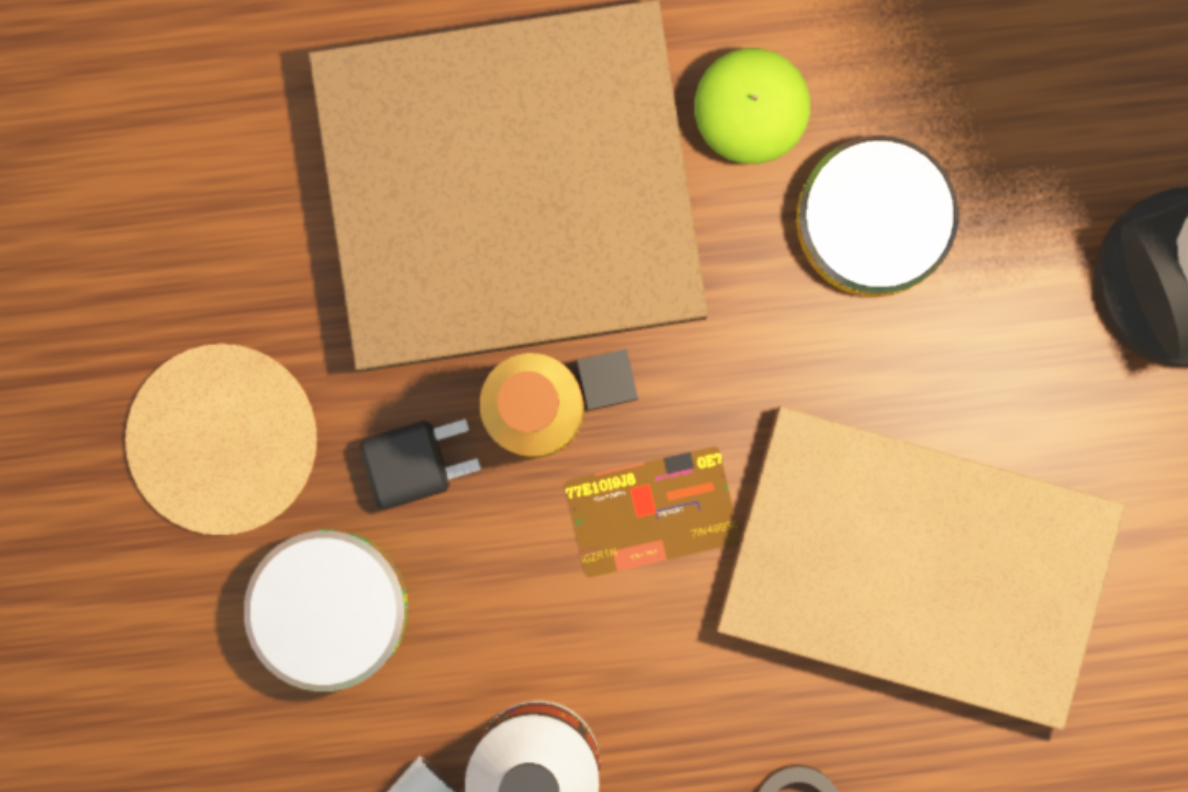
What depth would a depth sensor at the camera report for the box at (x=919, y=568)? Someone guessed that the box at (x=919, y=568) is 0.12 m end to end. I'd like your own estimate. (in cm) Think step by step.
True size ≈ 19.1 cm
Edge pixels: (745, 518), (1093, 616)
Size in pixels = √((1093 − 745)² + (616 − 518)²) = 362 px
Focal length ≈ 2820 px
Distance = focal length × true size / size in pixels = 2820 × 19.1 / 362 = 148.8 cm
